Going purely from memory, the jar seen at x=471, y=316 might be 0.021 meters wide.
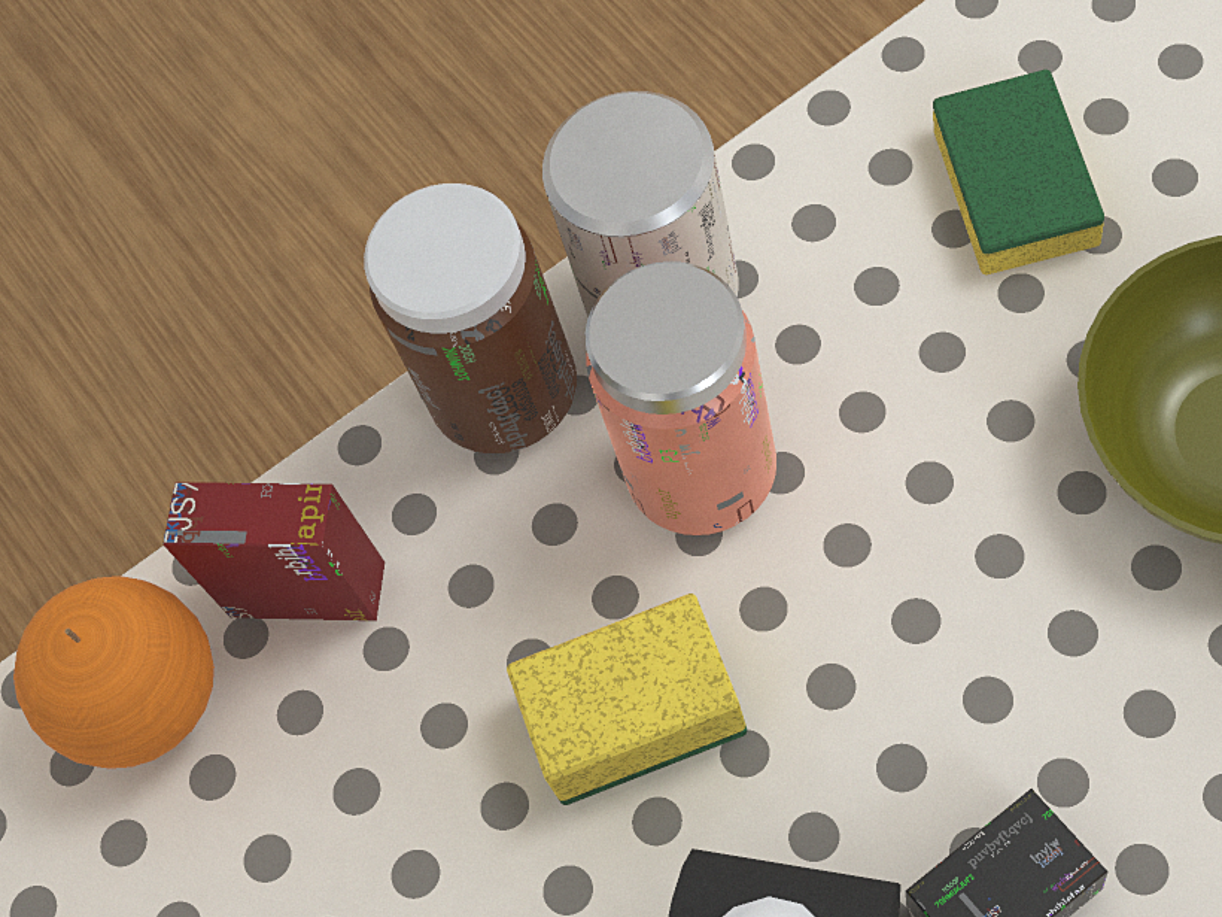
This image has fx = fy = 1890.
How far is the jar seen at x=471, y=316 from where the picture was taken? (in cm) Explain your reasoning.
Real size ≈ 6.8 cm
Edge pixels: (399, 354), (545, 281)
Size in pixels = sqrt((545 - 399)^2 + (354 - 281)^2) = 163 px
Depth = focal length * real size / size in pixels = 1890 * 6.8 / 163 = 78.8 cm
